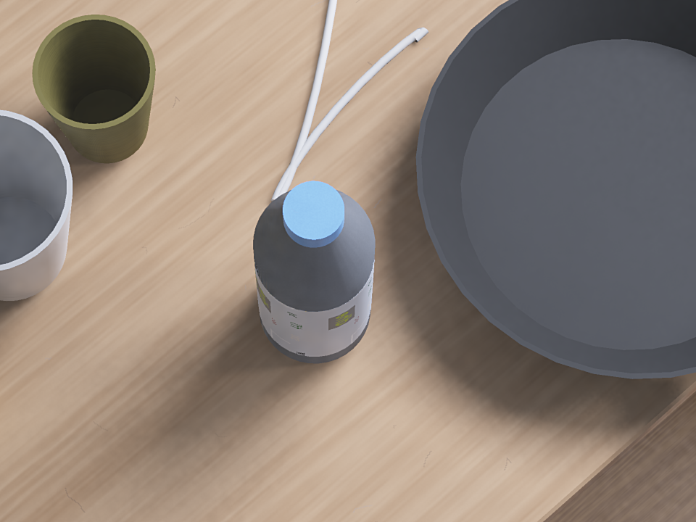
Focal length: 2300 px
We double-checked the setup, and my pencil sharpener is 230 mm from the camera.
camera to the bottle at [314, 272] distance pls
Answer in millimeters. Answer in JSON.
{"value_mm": 1140}
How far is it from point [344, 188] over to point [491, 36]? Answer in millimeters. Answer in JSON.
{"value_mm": 119}
